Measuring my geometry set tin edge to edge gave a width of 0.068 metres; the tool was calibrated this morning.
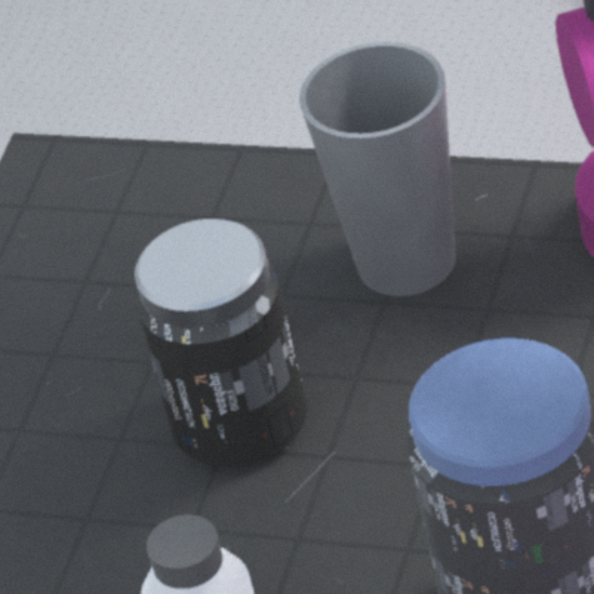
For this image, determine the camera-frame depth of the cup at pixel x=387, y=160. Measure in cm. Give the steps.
Actual size ~ 12.2 cm
Edges: (369, 44), (385, 294)
Size in the image = sqrt((385 - 369)**2 + (294 - 44)**2) = 251 px
Focal length ~ 3420 px
Depth = focal length * actual size / size in the image = 3420 * 12.2 / 251 = 166.2 cm
